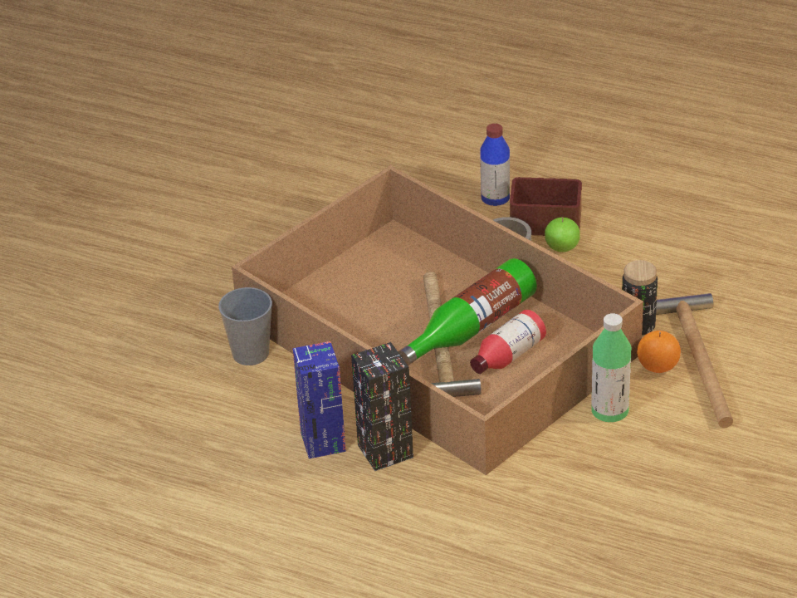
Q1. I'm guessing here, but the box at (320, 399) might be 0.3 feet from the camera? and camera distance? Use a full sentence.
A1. The z-distance from the camera to the box at (320, 399) is 11.2 feet.

